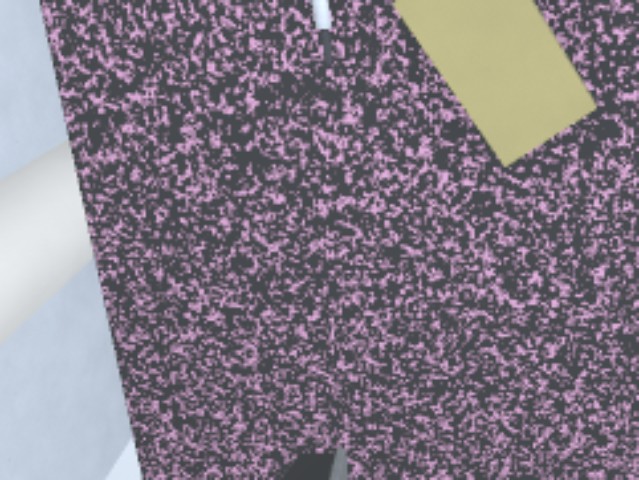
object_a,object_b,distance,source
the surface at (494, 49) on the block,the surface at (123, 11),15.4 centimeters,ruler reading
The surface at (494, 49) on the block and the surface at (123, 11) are 15.4 centimeters apart.
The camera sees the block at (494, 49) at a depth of 29.1 centimeters.
